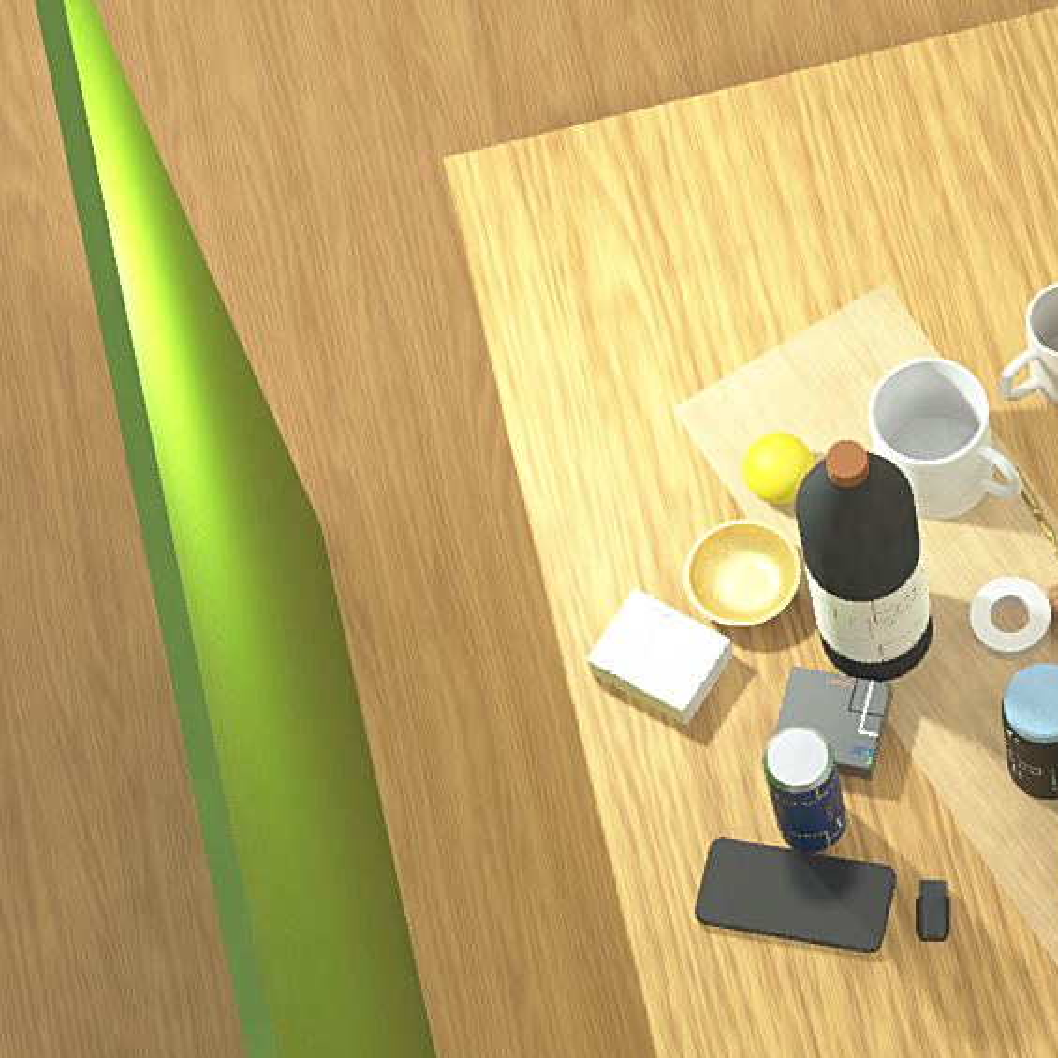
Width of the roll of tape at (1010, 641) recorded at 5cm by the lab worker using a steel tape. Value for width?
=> 5cm
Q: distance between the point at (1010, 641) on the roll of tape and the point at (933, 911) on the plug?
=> 19cm
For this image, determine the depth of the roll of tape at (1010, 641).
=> 291cm
